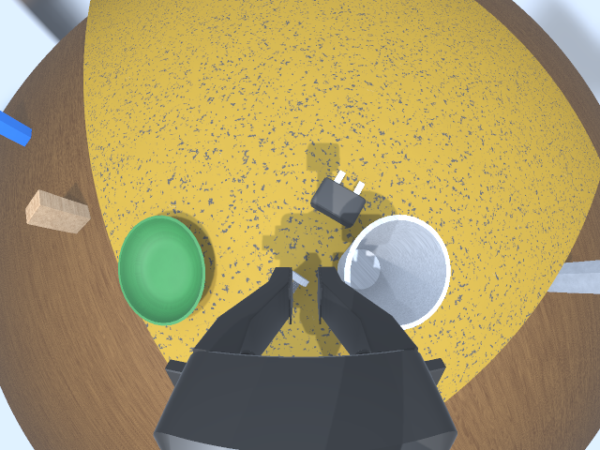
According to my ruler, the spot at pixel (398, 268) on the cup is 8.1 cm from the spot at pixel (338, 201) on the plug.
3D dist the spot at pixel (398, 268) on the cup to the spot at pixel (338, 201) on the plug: 8.1 cm
